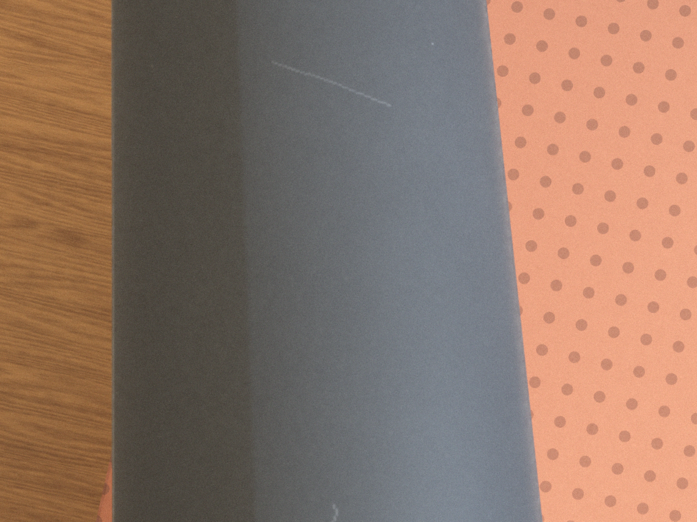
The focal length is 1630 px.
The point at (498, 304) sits 28.8 centimetres from the camera.
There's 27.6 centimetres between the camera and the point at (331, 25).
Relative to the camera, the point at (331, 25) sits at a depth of 27.6 centimetres.
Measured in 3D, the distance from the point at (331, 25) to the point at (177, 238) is 4.5 centimetres.
